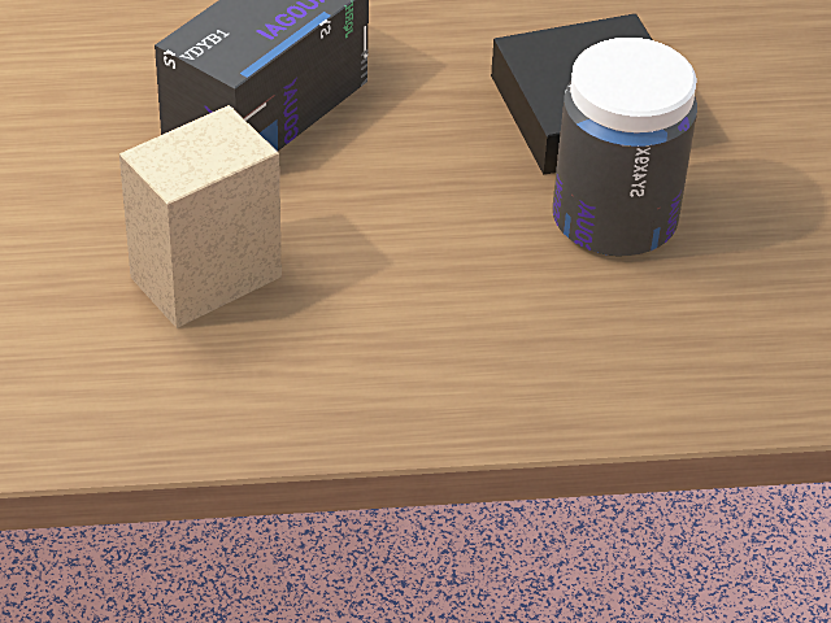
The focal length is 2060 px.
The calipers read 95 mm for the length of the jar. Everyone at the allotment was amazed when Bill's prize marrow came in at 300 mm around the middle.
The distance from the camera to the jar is 865 mm.
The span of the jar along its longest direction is 95 mm.
